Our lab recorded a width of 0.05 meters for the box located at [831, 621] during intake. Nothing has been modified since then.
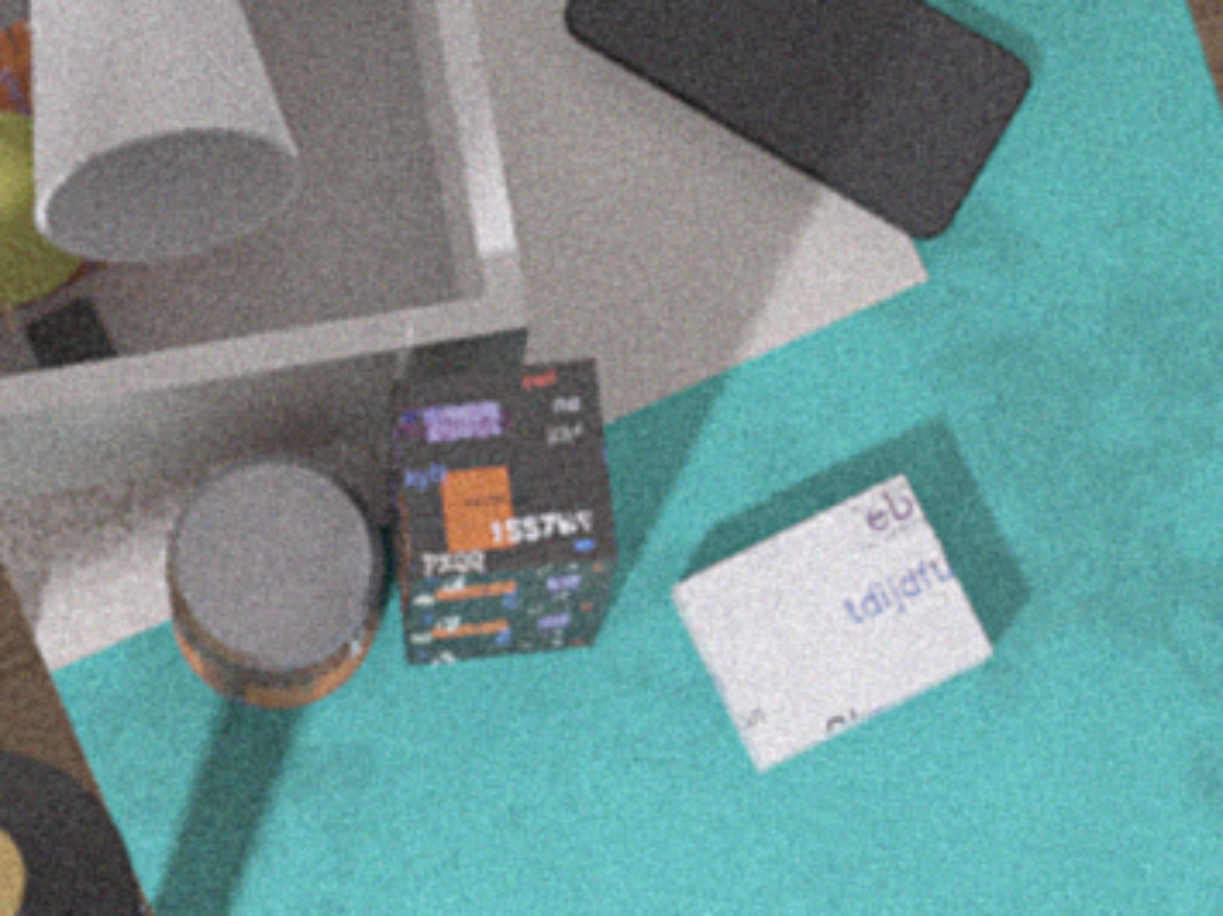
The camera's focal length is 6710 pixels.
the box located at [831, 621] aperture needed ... 0.05 meters.
